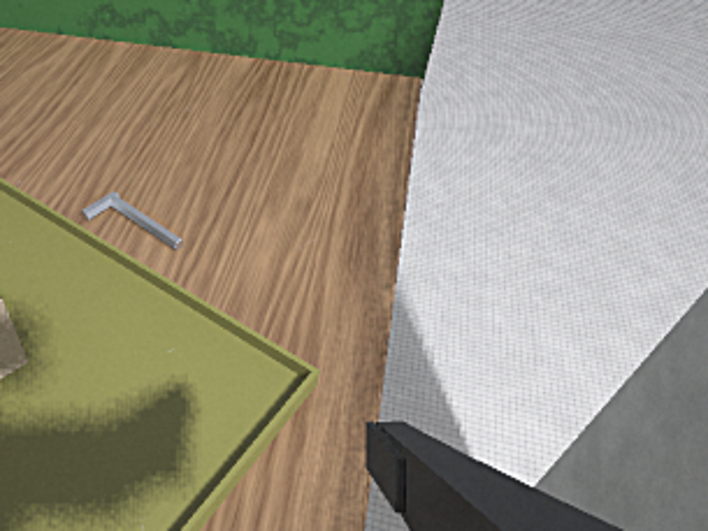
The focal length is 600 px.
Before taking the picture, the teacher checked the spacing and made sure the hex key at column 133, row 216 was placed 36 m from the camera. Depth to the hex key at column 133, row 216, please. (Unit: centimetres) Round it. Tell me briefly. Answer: 36 m can't be right. It looks like about 36 cm.
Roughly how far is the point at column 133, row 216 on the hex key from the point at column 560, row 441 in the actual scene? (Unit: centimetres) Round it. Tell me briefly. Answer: It comes to 111 cm.
